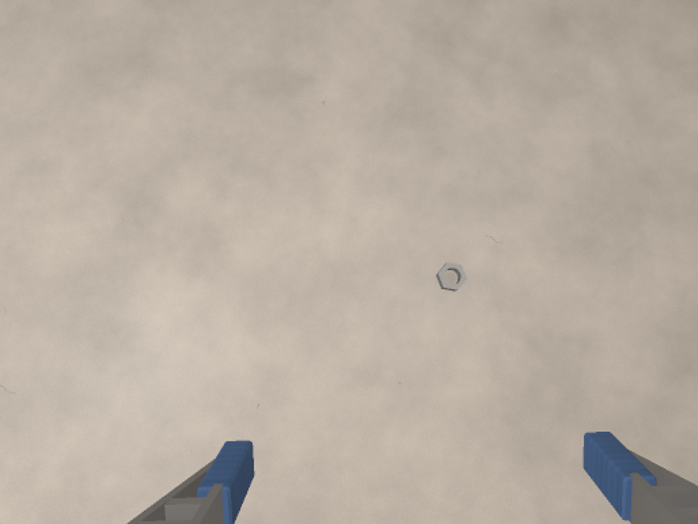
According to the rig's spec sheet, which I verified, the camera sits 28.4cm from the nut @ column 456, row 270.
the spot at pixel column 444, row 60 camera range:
31.4cm
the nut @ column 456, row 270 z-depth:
28.4cm
